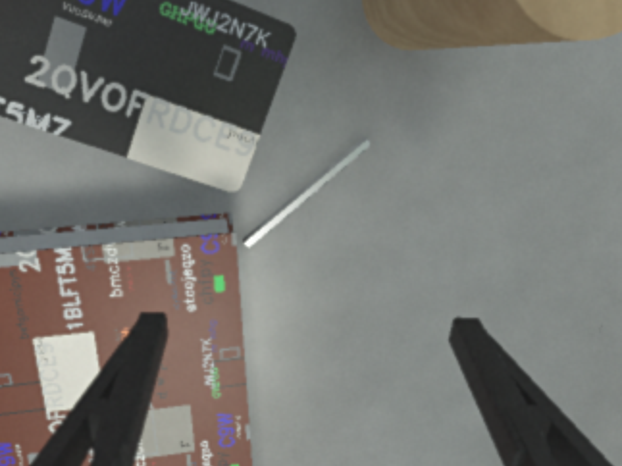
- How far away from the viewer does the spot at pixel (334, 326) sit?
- 182 millimeters
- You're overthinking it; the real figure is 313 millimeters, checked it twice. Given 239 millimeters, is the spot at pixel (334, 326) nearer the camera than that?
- No
